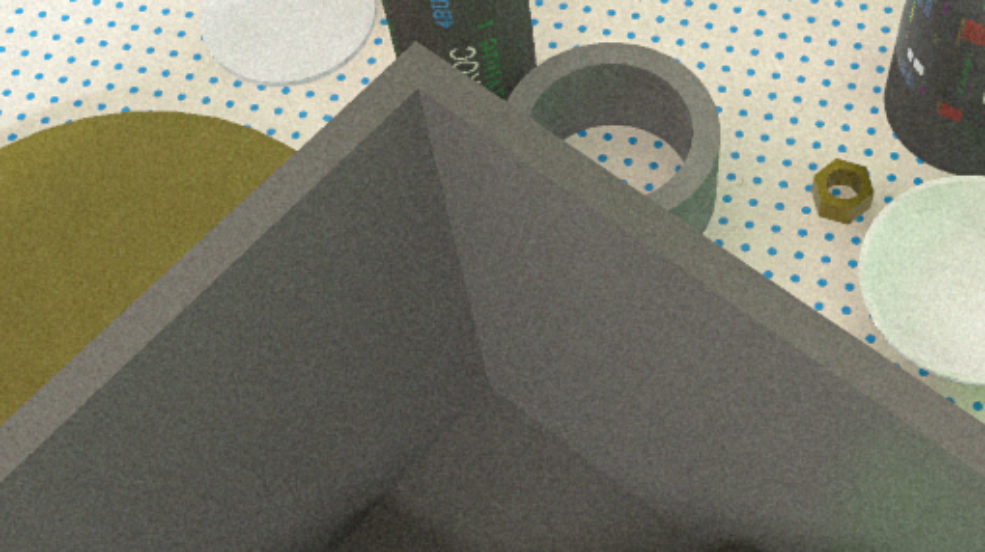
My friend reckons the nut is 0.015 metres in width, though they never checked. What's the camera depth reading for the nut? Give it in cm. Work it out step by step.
True size ~ 2.8 cm
Edges: (814, 183), (871, 199)
Size in the image = sqrt((871 - 814)**2 + (199 - 183)**2) = 59 px
Focal length ~ 1440 px
Depth = focal length * true size / size in the image = 1440 * 2.8 / 59 = 68.3 cm
